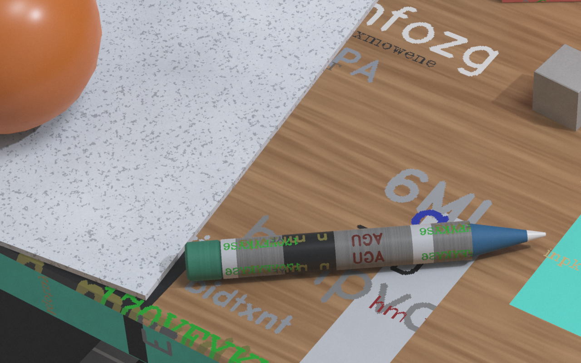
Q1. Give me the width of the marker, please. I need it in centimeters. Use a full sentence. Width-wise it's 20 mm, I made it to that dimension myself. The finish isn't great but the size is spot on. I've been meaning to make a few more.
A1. The span of the marker from edge to edge is 2cm.

